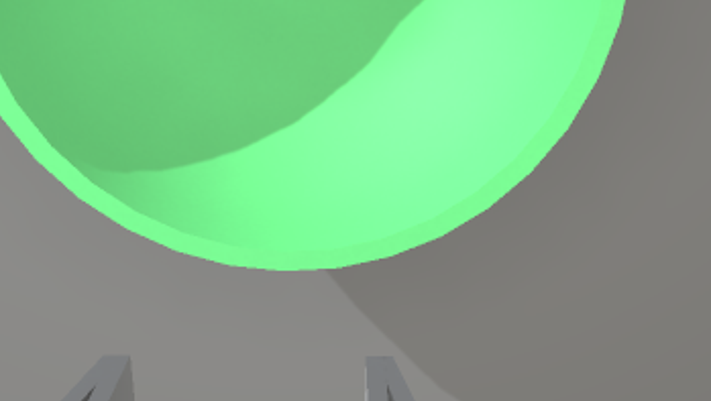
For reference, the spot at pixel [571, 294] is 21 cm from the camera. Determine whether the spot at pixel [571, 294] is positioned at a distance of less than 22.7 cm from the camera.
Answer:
yes
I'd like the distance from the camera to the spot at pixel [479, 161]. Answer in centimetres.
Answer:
about 16.7 cm
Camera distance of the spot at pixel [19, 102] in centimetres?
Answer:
about 15.7 cm
